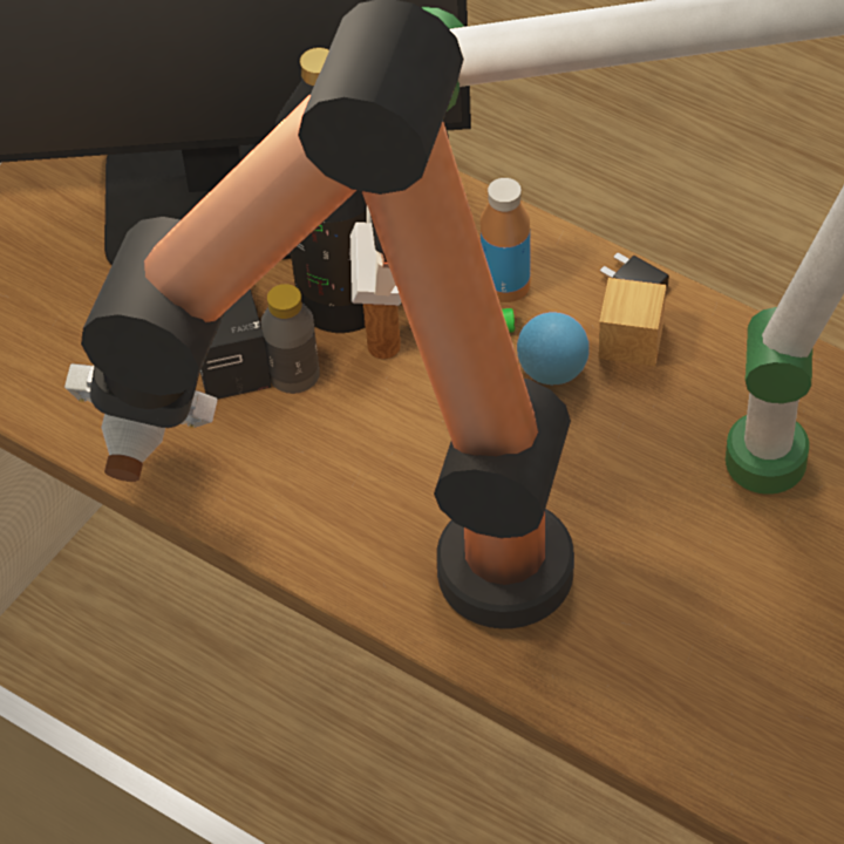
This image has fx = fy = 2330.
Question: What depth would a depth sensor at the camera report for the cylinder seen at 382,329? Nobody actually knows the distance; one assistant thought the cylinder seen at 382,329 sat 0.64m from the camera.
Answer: 2.15m

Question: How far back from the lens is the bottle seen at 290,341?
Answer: 2.1m

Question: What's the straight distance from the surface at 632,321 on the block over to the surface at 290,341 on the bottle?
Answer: 0.31m

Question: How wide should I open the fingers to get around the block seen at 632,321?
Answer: 0.06m

